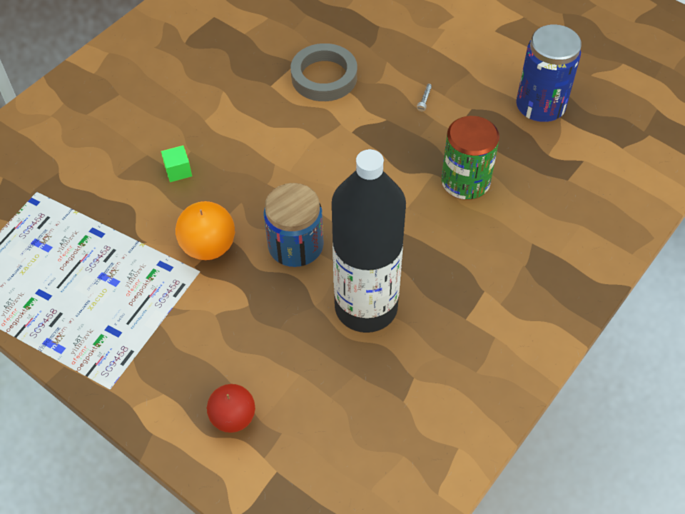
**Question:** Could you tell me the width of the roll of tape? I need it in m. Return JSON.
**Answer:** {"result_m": 0.11}

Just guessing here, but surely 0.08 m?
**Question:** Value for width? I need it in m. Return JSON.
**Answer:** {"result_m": 0.11}

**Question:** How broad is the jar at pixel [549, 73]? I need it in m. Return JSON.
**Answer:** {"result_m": 0.08}

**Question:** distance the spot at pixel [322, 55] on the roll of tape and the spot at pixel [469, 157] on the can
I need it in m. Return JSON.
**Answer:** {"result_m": 0.37}

